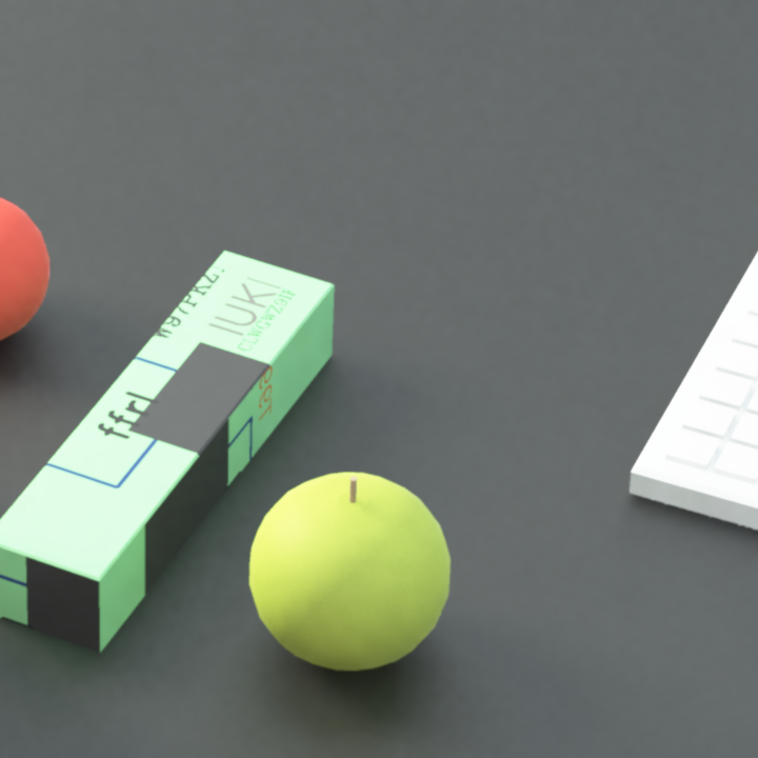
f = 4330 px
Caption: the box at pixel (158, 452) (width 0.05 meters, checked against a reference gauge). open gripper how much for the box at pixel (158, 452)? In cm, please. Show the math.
Actual span = 5.0 cm (your figure)
Answer: 5.0 cm
